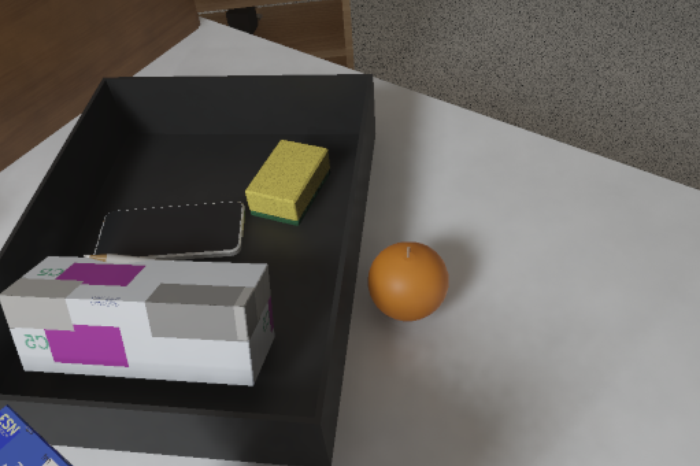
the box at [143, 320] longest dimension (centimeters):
20.8
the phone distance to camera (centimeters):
61.4
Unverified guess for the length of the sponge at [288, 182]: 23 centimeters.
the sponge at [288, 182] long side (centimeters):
8.9
